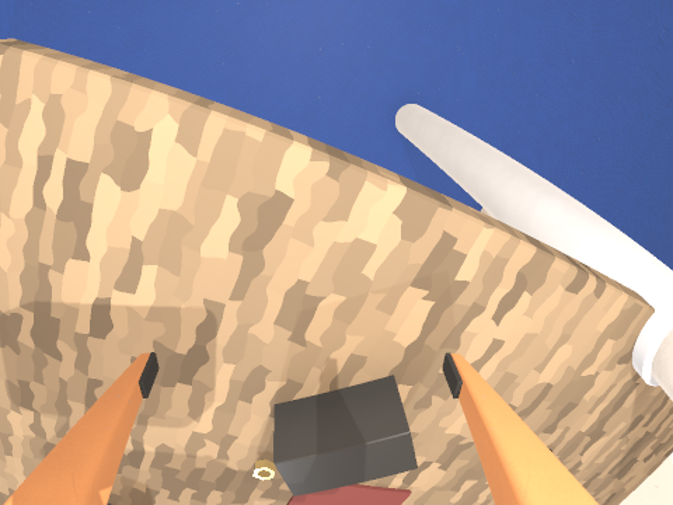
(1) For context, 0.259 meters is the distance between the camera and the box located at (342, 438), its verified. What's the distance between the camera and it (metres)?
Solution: 0.259 meters
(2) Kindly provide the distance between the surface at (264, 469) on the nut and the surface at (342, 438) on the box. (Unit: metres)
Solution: 0.101 meters
